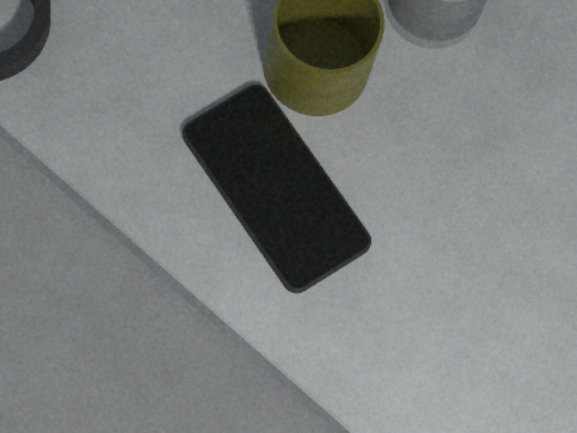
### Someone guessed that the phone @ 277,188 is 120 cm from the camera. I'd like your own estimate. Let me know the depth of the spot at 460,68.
Around 160 cm

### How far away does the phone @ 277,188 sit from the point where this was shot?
Around 155 cm

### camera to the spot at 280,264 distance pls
Around 154 cm

